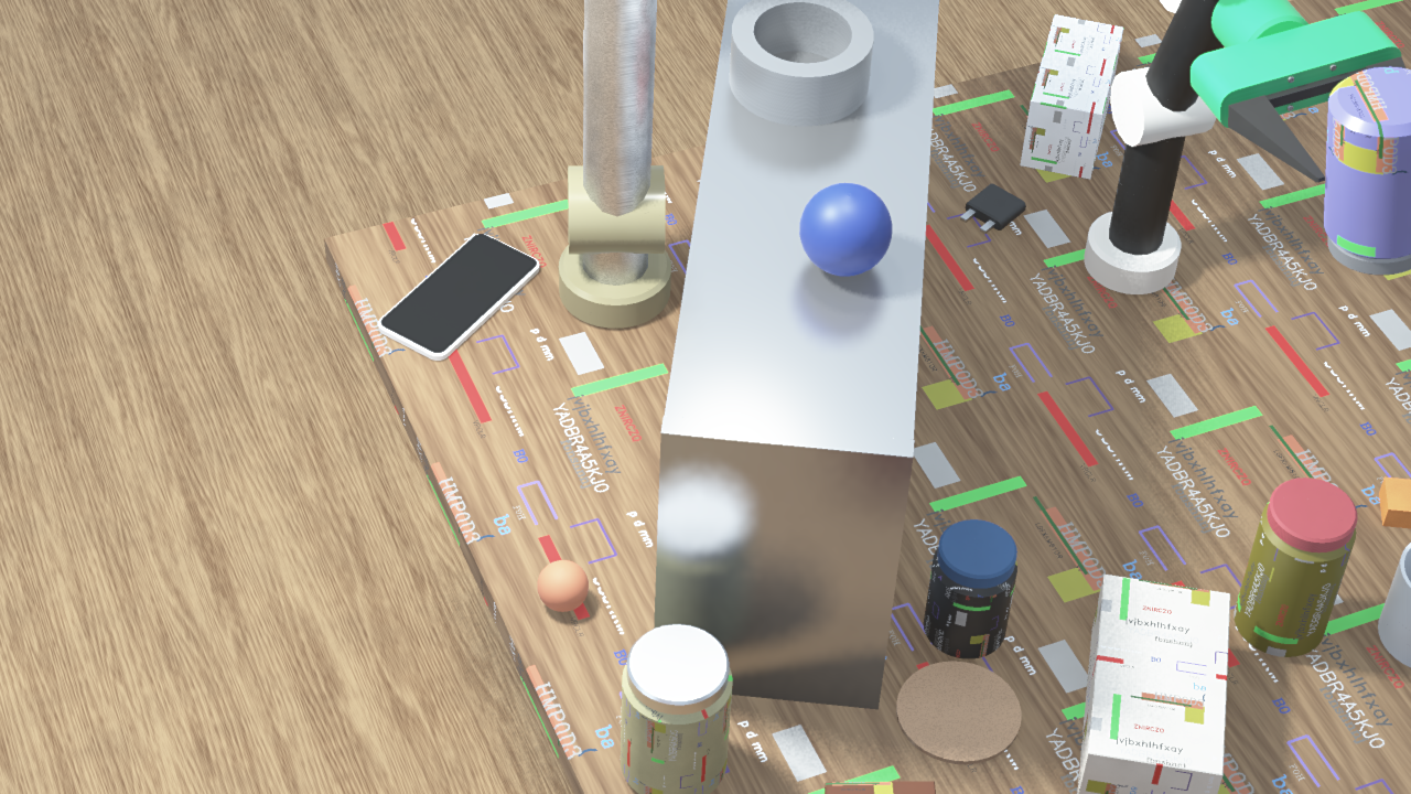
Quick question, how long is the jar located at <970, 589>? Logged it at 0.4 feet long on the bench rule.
0.4 feet

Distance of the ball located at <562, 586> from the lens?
~7.2 feet

